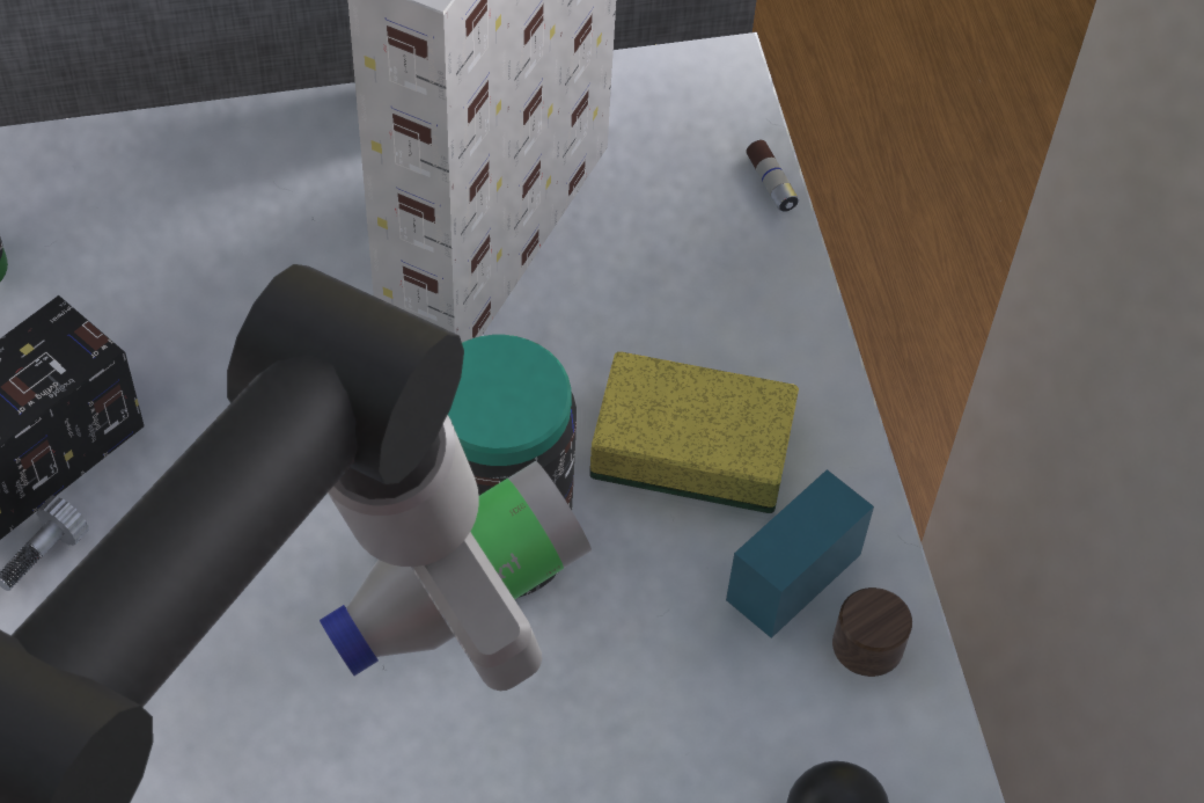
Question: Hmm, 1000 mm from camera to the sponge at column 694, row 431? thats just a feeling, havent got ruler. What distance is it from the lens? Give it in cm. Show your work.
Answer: Actual size ≈ 10.7 cm
Opposite edges: (600, 413), (786, 449)
Size in the image = √((786 − 600)² + (449 − 413)²) = 189 px
Focal length ≈ 2110 px
Distance from the camera = focal length × actual size ÷ size in the image = 2110 × 10.7 ÷ 189 = 119.5 cm
